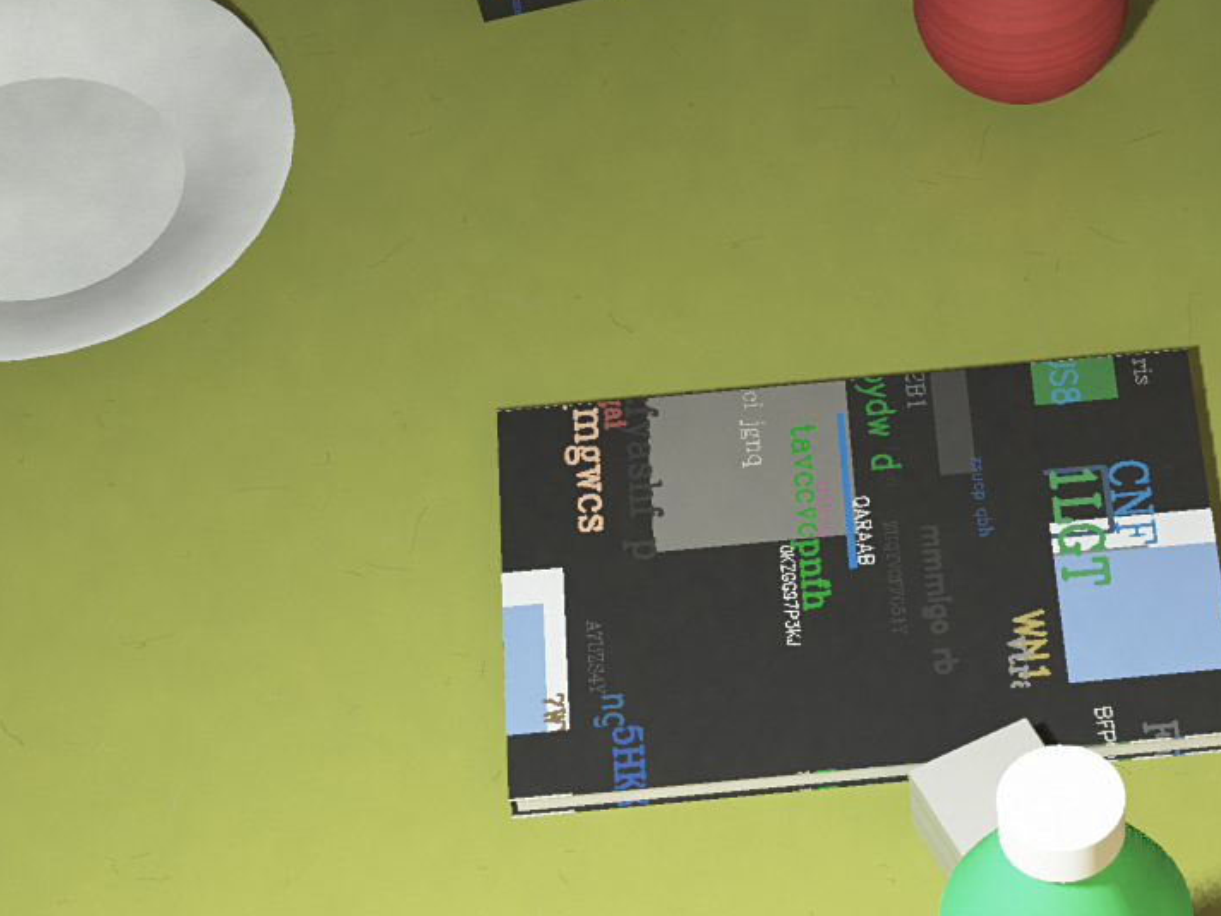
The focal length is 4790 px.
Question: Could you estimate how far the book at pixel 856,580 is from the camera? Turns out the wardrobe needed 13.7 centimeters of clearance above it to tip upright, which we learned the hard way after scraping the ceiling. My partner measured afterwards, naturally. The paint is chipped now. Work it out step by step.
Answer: True size ≈ 20.3 cm
Edges: (503, 614), (1215, 550)
Size in pixels = √((1215 − 503)² + (614 − 550)²) = 715 px
Distance = focal length × true size ÷ size in pixels = 4790 × 20.3 ÷ 715 = 136.0 cm
